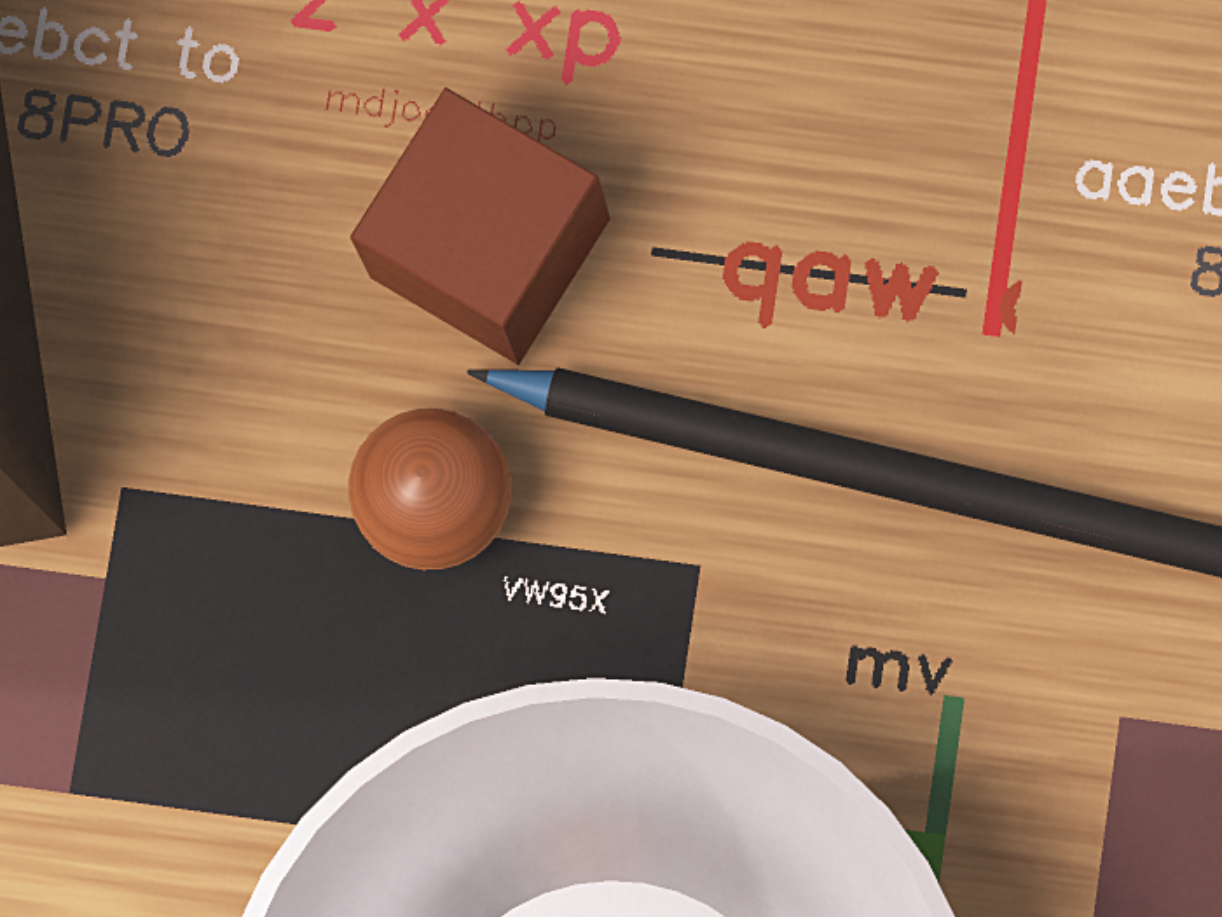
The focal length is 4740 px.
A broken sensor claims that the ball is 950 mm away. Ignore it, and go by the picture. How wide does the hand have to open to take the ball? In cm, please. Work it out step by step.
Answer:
Depth: about 75.3 cm
Endpoints: (359, 524), (501, 453)
Apparent size = sqrt((501 - 359)^2 + (524 - 453)^2) = 159 px
Physical size = depth * apparent size / focal length = 75.3 * 159 / 4740 = 2.5 cm
